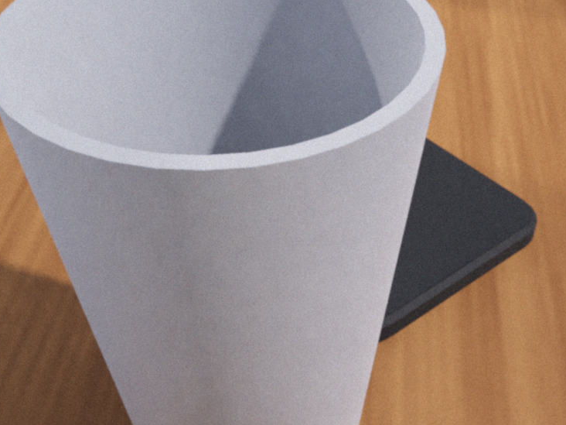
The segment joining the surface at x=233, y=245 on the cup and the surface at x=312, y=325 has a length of 25 millimeters.
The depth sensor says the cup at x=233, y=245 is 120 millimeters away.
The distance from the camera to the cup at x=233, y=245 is 120 millimeters.
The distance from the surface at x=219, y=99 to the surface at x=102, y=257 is 60 millimeters.
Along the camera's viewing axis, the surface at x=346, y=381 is 161 millimeters out.
